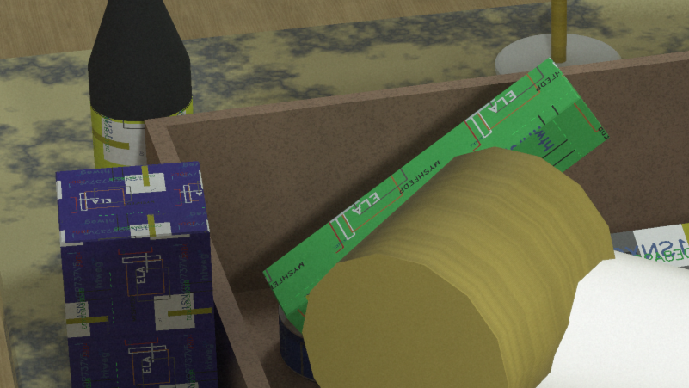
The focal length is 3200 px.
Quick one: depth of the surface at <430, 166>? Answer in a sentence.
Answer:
The depth is 1.77 m.
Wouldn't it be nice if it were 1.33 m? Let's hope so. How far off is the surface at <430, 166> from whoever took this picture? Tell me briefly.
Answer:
Roughly 1.77 m.
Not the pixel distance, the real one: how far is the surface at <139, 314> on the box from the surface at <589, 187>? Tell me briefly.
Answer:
About 0.42 m apart.
